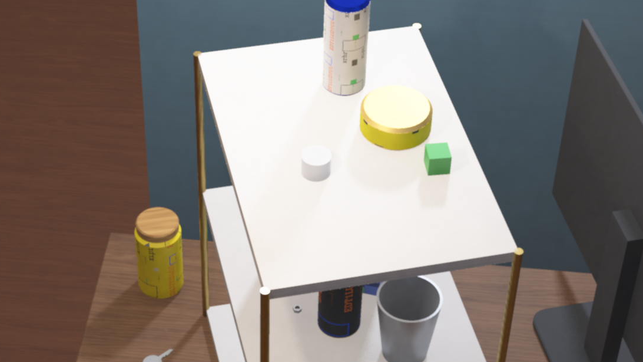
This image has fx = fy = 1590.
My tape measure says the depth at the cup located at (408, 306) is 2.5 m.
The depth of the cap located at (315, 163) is 2.33 m.
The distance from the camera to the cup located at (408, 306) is 2.5 m.
